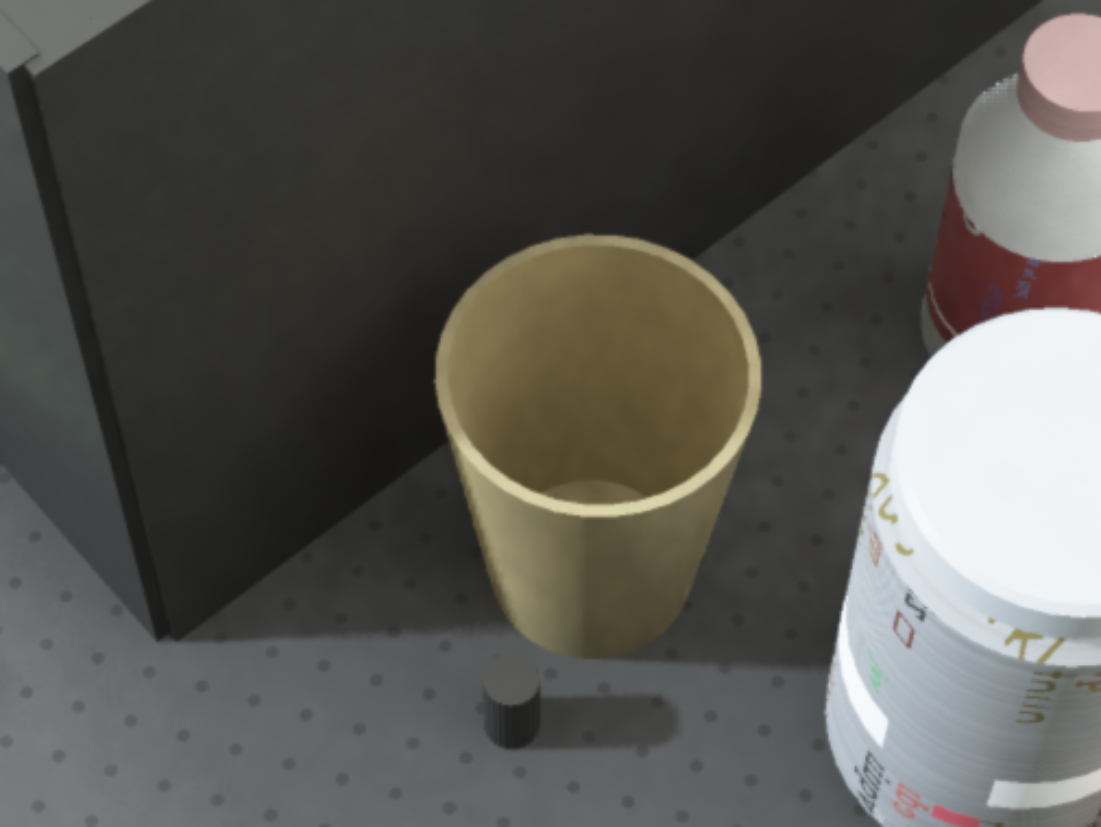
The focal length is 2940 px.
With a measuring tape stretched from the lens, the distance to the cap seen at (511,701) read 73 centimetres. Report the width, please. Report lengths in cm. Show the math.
Distance from the camera = 73.0 cm (given)
Opposite edges: (485, 701), (539, 701)
Size in pixels = 539 - 485 = 54 px
Actual size = distance from the camera × size in pixels / focal length = 73.0 × 54 / 2940 = 1.3 cm
